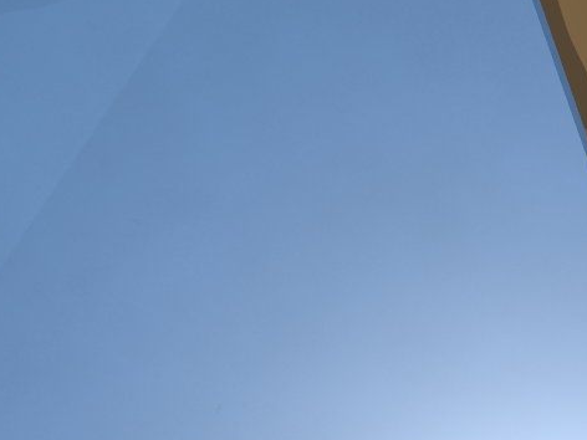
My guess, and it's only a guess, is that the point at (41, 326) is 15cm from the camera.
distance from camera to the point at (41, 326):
76cm
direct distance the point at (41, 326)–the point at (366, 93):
10cm
